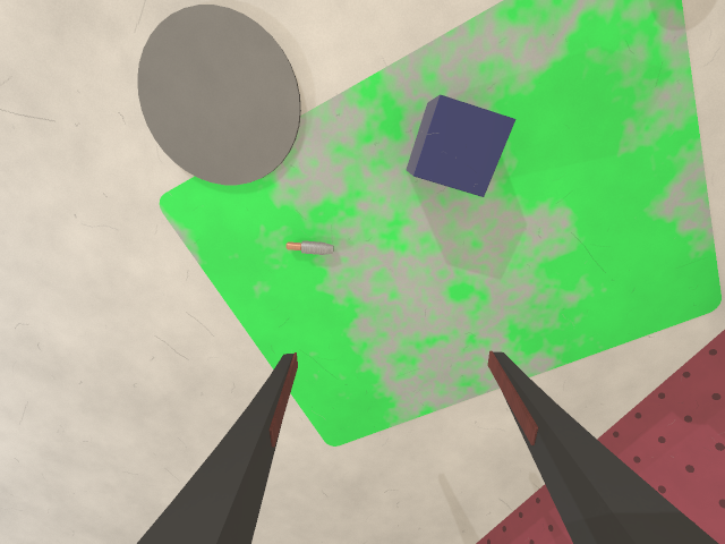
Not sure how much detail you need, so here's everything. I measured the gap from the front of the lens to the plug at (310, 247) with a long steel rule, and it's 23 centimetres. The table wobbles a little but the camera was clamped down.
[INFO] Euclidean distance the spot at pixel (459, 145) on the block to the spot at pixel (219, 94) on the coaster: 14.4 centimetres
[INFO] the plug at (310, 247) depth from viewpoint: 23 centimetres
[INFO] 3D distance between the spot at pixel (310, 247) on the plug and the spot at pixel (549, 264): 16.9 centimetres
